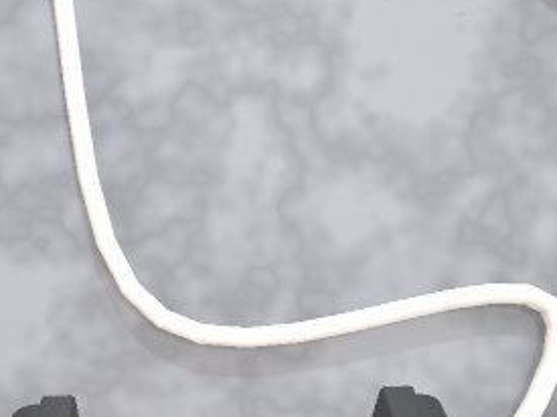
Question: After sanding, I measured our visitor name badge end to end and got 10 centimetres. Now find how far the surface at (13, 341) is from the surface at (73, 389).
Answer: 2.5 centimetres

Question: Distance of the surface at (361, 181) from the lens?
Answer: 20.2 centimetres

